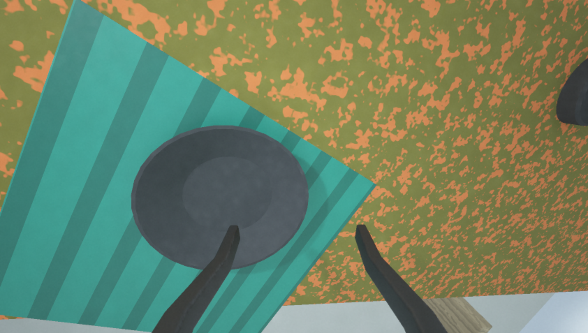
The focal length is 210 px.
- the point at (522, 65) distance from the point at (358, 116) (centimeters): 20.8
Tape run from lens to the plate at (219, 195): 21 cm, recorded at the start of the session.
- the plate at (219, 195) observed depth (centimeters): 21
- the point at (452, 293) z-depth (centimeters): 41
